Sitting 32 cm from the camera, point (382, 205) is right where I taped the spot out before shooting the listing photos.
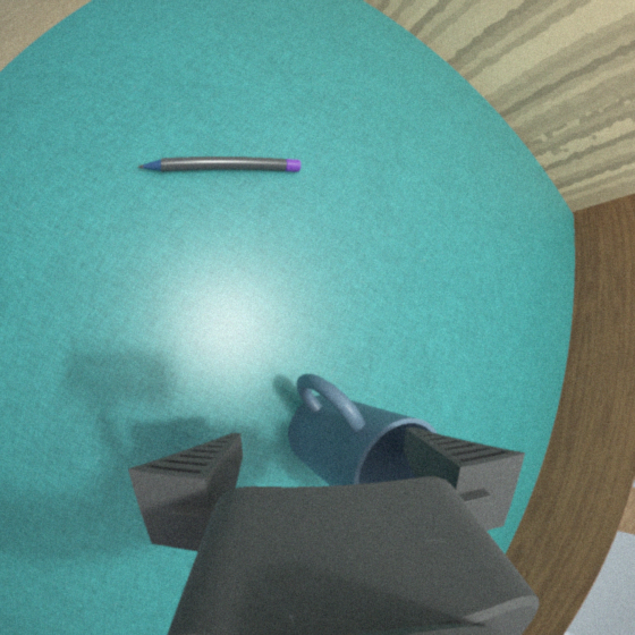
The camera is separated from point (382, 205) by 32 cm.
